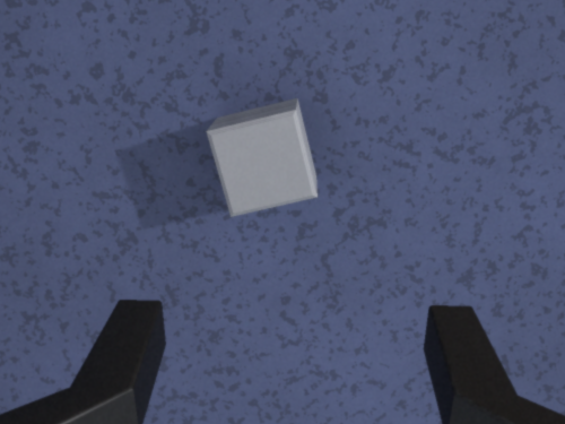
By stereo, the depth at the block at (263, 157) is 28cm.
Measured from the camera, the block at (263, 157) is 28cm away.
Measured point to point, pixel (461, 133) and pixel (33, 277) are 22.9cm apart.
